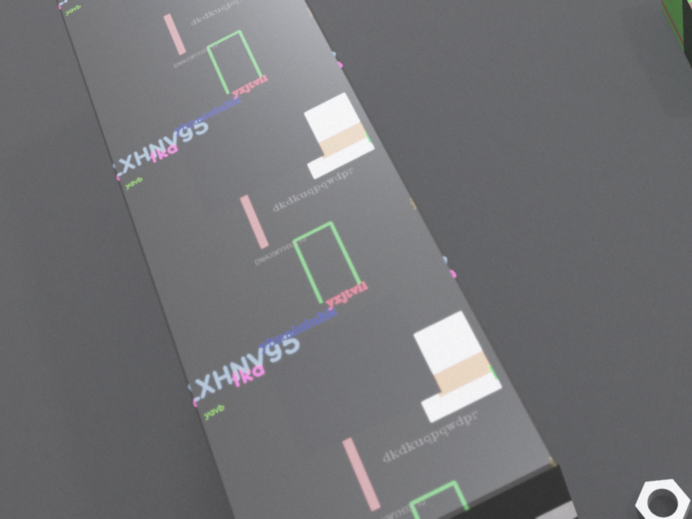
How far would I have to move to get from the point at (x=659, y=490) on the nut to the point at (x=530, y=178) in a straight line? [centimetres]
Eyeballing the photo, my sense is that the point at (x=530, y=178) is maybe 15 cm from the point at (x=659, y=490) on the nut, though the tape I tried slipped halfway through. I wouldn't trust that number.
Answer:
14.8
